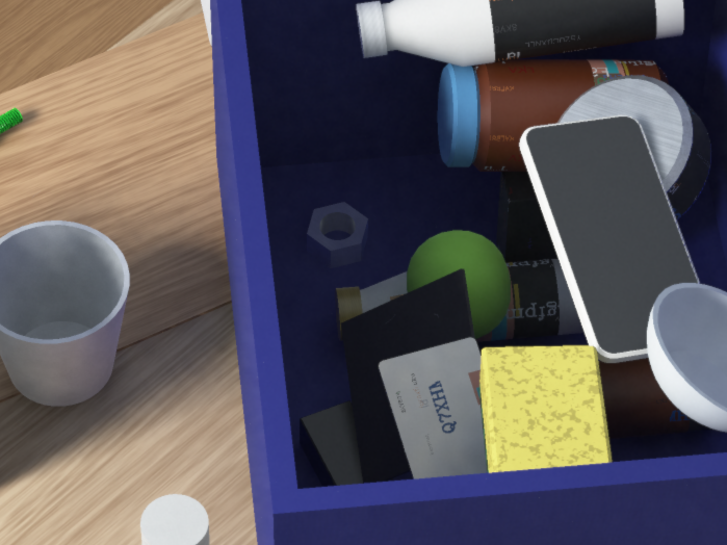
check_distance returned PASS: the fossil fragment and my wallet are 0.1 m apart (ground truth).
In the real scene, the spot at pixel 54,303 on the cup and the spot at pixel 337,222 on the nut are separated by 0.17 m, point to point.
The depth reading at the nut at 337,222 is 1.94 m.
